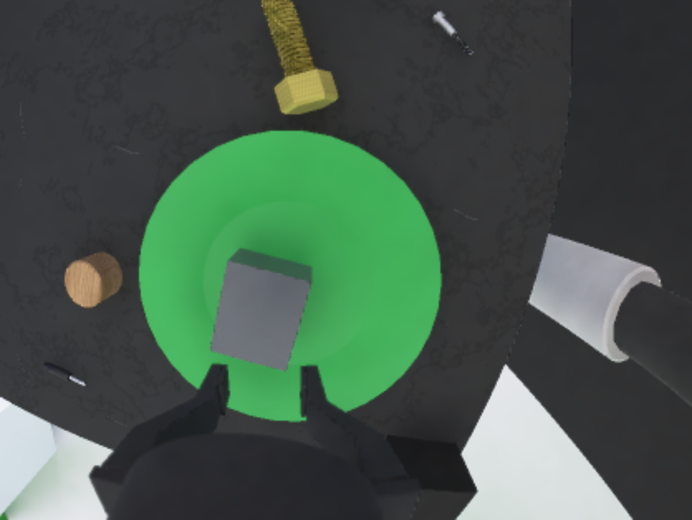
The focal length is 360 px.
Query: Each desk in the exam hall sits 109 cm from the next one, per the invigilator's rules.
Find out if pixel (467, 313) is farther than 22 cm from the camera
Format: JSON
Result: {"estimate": true}
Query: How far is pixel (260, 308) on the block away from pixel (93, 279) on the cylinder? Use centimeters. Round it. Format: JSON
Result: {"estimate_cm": 12}
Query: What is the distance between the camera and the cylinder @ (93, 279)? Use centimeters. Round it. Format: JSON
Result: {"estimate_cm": 20}
